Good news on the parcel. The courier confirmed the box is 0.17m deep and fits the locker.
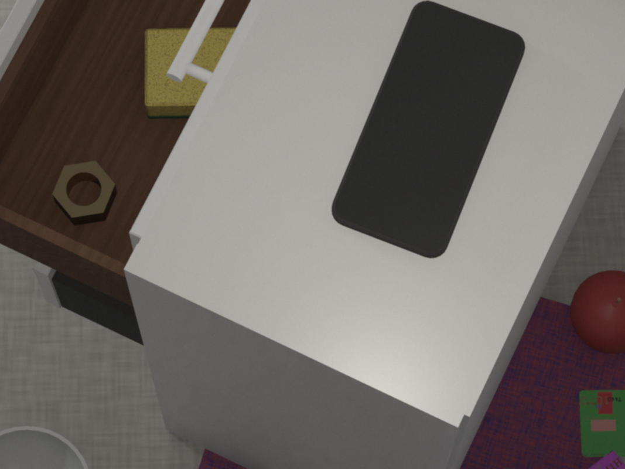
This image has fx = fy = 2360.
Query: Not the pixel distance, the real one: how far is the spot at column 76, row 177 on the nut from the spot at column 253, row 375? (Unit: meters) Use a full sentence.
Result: Measured in 3D, the distance from the spot at column 76, row 177 on the nut to the spot at column 253, row 375 is 0.23m.
